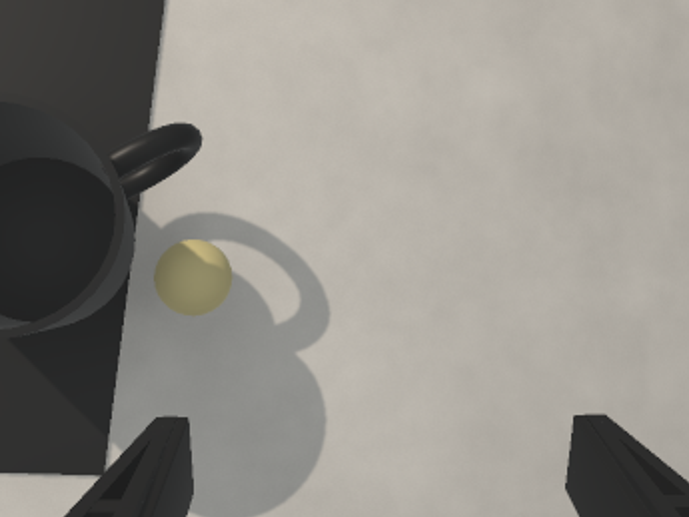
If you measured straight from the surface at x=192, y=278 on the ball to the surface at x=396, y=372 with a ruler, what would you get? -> It's about 12 centimetres.
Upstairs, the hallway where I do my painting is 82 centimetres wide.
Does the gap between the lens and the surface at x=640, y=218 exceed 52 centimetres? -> no
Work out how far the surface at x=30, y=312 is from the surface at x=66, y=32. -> About 13 centimetres.
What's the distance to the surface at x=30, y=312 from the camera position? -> Close to 29 centimetres.
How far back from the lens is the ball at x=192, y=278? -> About 28 centimetres from the camera.
